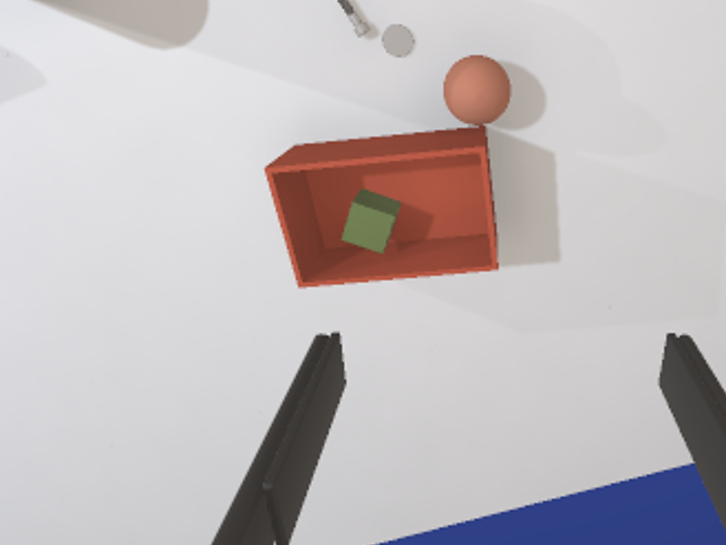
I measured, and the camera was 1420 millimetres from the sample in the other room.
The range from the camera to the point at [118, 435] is 563 millimetres.
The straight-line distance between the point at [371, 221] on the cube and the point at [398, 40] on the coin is 119 millimetres.
